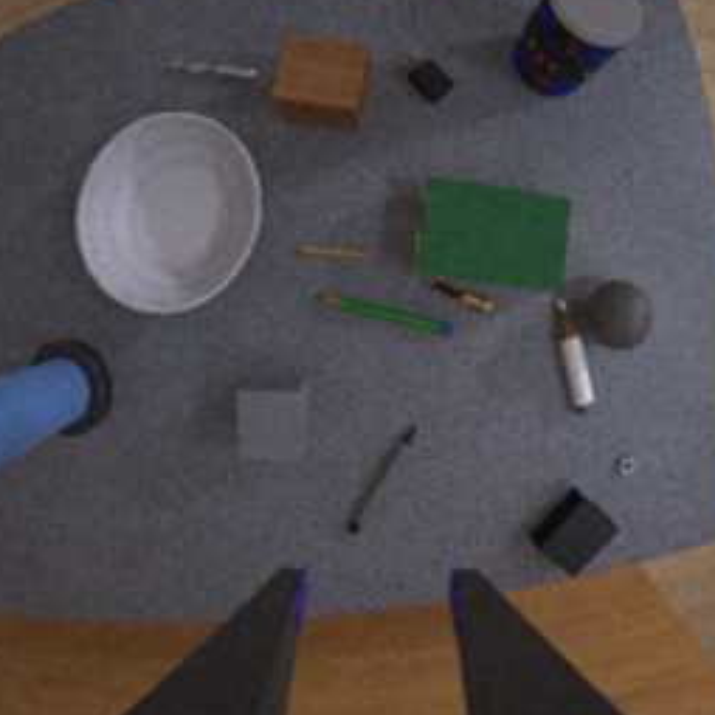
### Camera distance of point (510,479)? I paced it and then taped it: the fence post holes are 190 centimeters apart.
Approx. 44 centimeters

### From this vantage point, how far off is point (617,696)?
Approx. 46.3 centimeters

